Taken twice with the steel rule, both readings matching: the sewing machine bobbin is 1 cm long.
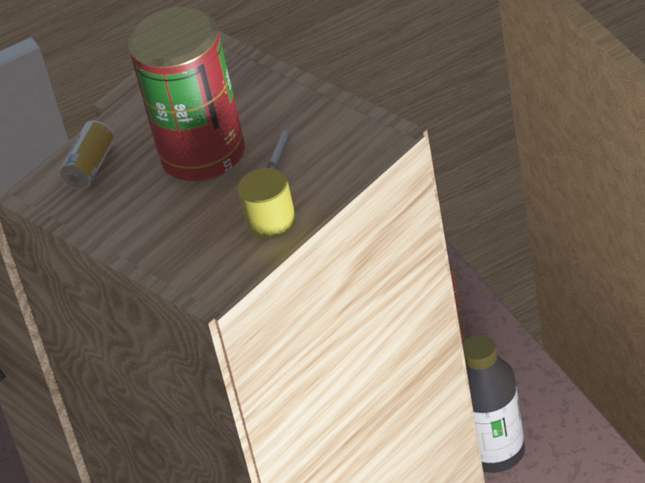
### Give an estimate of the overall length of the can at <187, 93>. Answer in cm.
About 13 cm

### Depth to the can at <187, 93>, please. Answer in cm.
About 171 cm

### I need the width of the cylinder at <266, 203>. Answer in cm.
About 4 cm

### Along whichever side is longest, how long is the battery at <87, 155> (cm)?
About 6 cm

